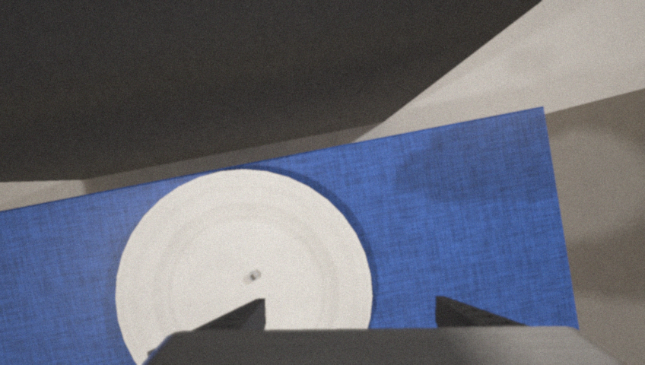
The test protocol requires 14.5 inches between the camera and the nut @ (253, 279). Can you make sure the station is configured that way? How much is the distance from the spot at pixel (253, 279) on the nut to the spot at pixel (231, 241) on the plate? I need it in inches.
Approx. 1.8 inches.

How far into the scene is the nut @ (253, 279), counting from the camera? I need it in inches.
Approx. 11.4 inches.

